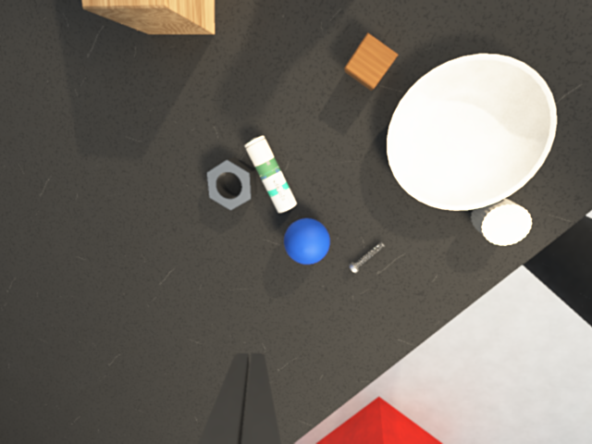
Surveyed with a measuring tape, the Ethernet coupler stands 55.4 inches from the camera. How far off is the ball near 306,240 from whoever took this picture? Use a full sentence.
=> The z-distance from the camera to the ball near 306,240 is 10 inches.
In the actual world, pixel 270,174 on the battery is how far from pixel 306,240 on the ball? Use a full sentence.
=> Taking depth into account, pixel 270,174 on the battery and pixel 306,240 on the ball are 2.5 inches apart.
